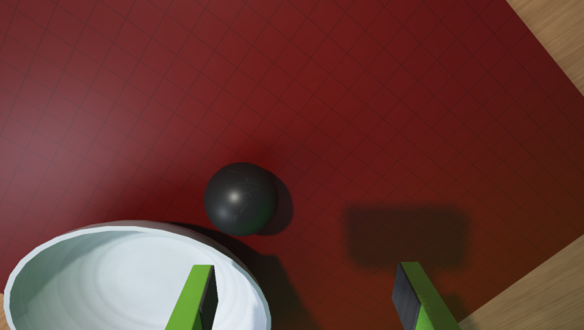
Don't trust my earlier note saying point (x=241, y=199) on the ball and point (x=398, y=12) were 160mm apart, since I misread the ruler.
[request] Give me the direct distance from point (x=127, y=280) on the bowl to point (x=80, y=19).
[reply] Roughly 172mm.
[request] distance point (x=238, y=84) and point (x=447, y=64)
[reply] Roughly 117mm.
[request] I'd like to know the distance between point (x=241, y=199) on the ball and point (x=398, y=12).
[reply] Roughly 126mm.
